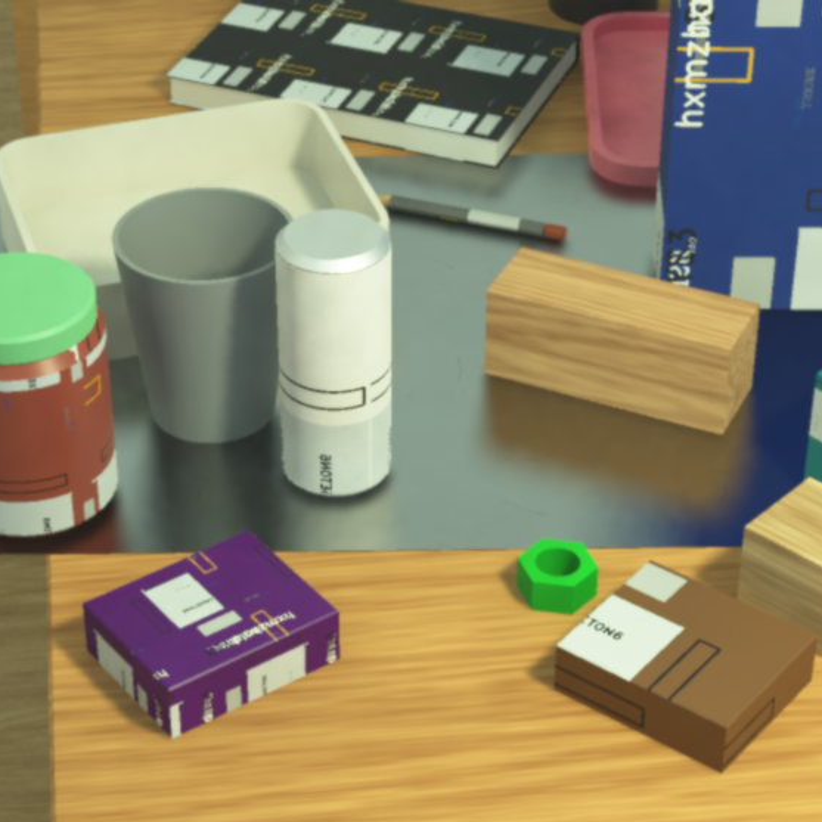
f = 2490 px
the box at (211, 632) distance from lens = 107.7 cm
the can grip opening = 5.2 cm
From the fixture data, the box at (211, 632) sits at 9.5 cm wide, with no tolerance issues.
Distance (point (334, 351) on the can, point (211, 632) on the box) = 15.1 cm
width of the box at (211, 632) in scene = 9.5 cm
